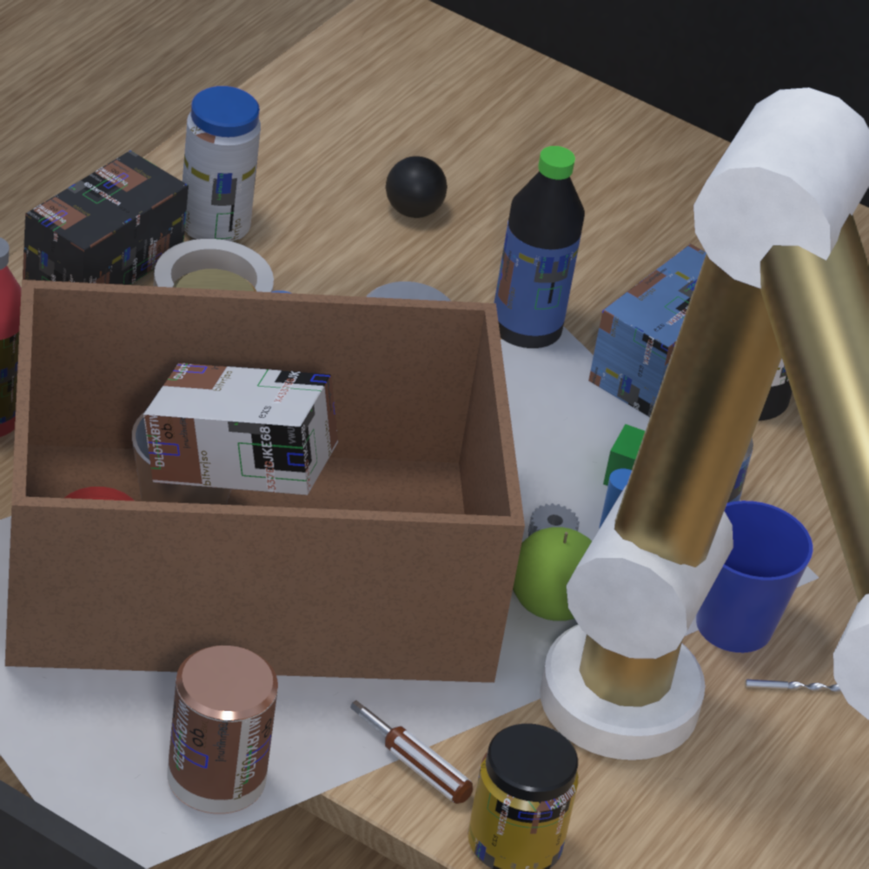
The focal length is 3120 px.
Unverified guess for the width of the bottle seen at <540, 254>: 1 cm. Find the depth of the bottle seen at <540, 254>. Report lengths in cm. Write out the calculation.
Physical span ≈ 6.4 cm
Opposite edges: (505, 240), (577, 253)
Span in the image = sqrt((577 - 505)^2 + (253 - 240)^2) = 73 px
Distance from the camera = focal length * physical span / span in the image = 3120 * 6.4 / 73 = 273.5 cm
